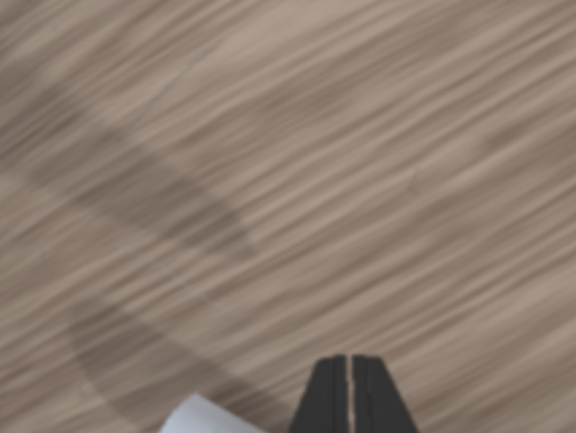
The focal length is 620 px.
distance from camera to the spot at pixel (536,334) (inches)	4.5
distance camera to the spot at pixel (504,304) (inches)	4.6
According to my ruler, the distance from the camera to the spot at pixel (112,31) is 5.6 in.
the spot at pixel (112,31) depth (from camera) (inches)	5.6
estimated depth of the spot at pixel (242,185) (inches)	5.2
